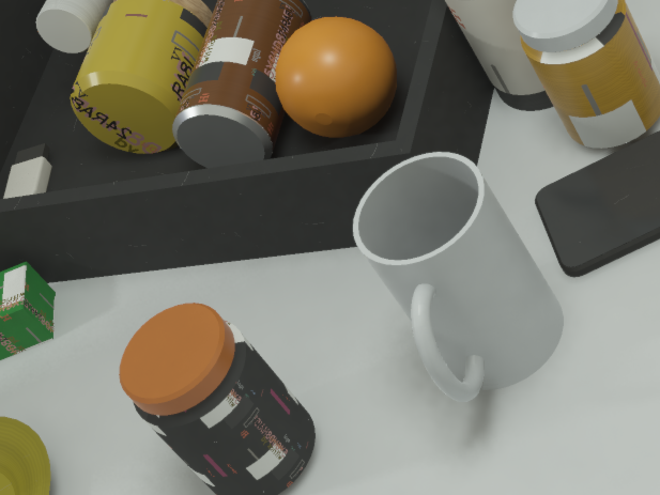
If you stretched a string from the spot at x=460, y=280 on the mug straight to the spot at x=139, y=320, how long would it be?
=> 11.6 inches.
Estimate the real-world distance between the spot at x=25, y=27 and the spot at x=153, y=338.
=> 18.2 inches.
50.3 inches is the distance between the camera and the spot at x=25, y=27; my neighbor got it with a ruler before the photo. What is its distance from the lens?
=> 50.3 inches.
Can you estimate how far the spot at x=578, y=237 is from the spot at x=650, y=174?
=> 2.1 inches.
